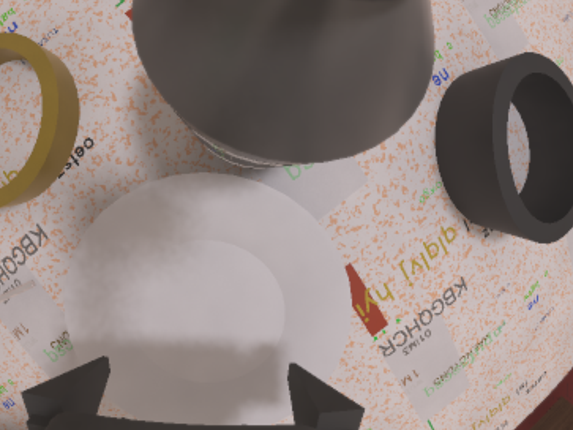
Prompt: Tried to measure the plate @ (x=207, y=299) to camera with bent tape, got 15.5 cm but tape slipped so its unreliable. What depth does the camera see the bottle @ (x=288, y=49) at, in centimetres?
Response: About 4.3 cm.

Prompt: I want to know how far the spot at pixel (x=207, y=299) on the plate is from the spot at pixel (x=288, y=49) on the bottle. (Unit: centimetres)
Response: About 14.2 cm.

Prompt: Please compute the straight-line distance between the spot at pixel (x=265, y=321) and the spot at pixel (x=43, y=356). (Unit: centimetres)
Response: About 13.9 cm.

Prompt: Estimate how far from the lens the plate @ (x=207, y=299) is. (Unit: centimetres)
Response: About 16.3 cm.

